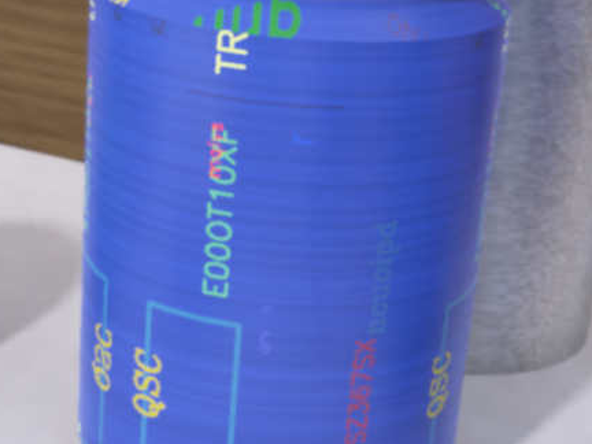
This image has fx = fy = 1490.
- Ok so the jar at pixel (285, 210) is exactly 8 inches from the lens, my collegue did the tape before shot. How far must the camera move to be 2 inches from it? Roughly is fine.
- That would be 6 inches.
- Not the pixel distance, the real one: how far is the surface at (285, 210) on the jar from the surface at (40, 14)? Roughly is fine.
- Measured point to point, the surface at (285, 210) on the jar and the surface at (40, 14) are 21 inches apart.
